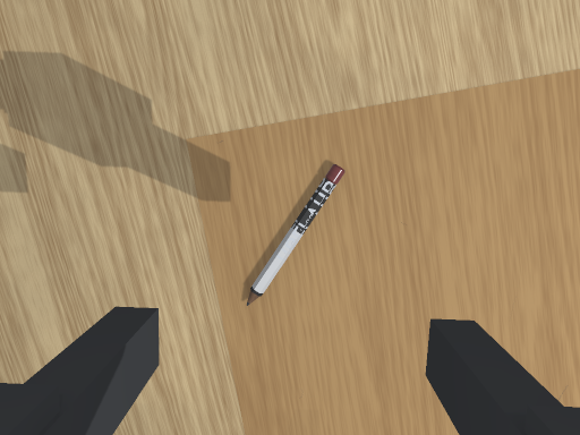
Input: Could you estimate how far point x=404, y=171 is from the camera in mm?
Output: 236
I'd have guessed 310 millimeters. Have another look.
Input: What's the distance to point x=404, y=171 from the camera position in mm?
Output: 236
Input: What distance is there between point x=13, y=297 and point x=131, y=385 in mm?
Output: 194
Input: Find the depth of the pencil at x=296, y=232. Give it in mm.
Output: 236
